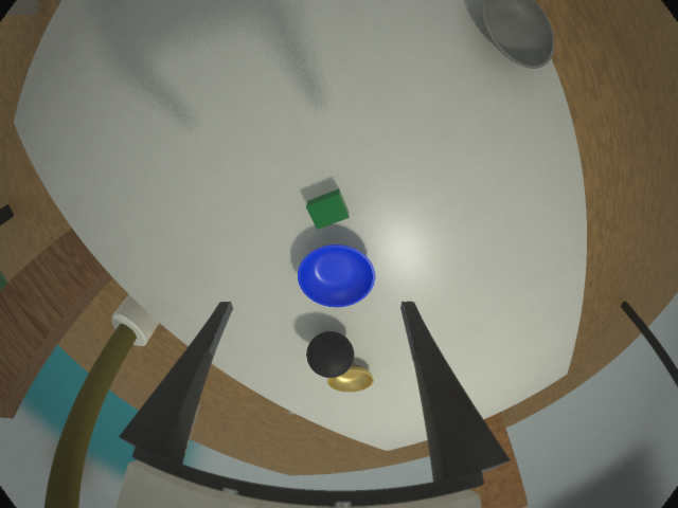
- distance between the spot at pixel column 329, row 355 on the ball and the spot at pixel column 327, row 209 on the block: 183 mm
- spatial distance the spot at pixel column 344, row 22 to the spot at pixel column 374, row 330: 378 mm
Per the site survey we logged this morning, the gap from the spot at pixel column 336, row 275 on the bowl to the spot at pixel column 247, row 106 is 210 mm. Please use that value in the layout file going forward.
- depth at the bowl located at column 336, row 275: 301 mm
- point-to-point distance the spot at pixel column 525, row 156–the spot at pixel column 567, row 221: 138 mm
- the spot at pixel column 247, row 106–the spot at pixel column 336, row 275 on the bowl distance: 210 mm
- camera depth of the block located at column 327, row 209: 243 mm
